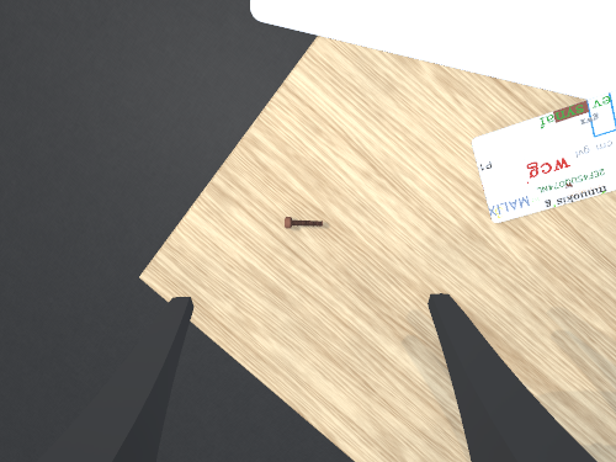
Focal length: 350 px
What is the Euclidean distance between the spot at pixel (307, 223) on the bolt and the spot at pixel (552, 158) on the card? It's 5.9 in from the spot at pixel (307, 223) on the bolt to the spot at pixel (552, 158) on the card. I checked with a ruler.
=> 5.9 in.
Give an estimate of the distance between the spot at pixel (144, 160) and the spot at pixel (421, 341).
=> Approximately 43.7 in.
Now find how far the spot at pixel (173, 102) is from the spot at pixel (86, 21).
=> Approximately 14 in.
